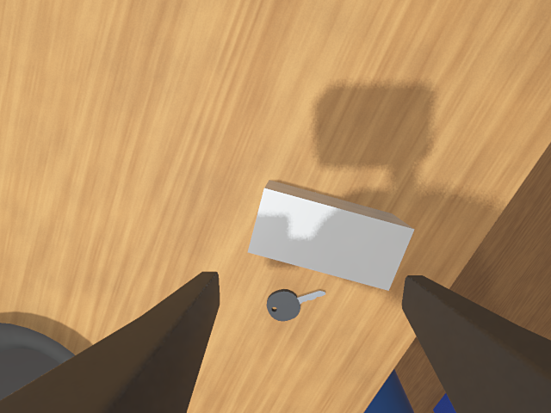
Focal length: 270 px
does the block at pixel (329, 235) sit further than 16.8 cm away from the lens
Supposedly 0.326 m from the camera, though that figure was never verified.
no
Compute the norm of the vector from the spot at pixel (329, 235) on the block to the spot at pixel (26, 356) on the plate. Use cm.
26.1
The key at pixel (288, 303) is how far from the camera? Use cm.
18.9
